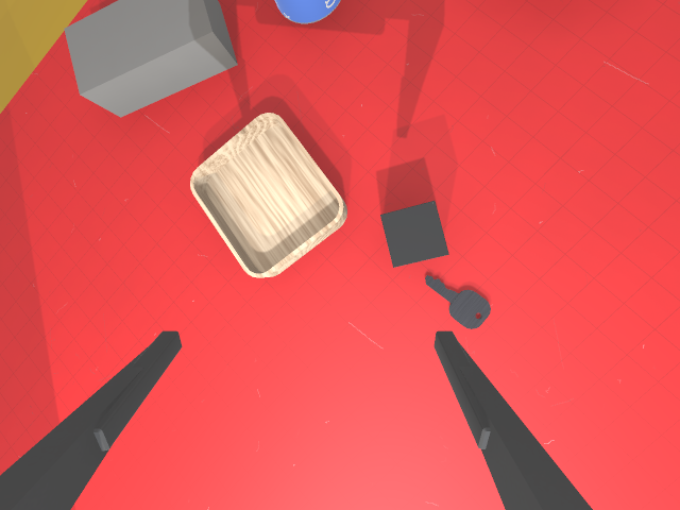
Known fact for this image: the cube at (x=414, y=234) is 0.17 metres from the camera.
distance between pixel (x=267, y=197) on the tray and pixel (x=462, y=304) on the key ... 0.15 metres
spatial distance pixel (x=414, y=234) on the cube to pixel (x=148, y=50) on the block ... 0.22 metres
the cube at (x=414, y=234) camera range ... 0.17 metres
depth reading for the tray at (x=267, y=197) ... 0.22 metres
